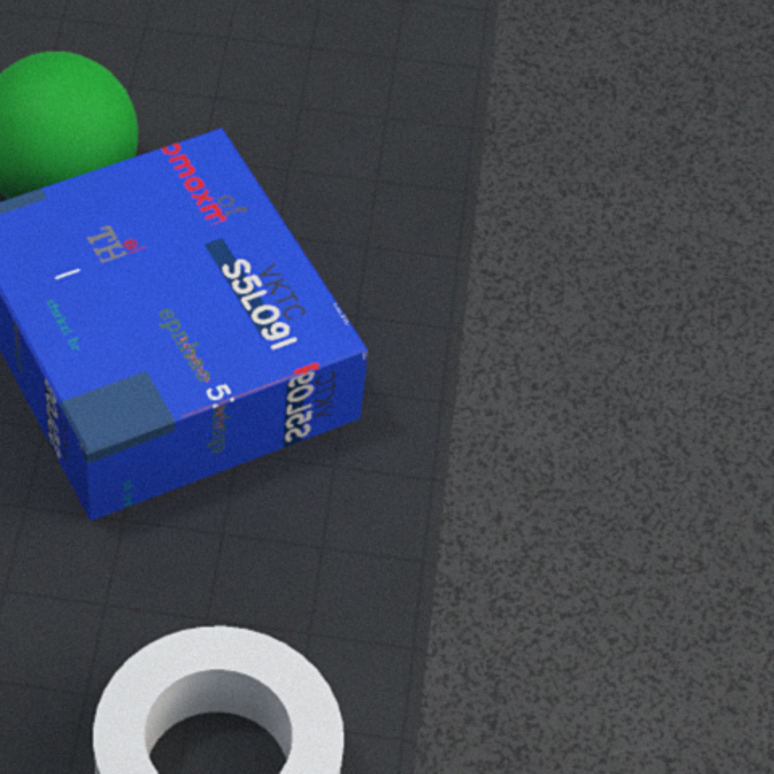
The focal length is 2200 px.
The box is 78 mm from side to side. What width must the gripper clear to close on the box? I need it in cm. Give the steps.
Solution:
Actual size = 7.8 cm (as stated)
So the width is 7.8 cm.
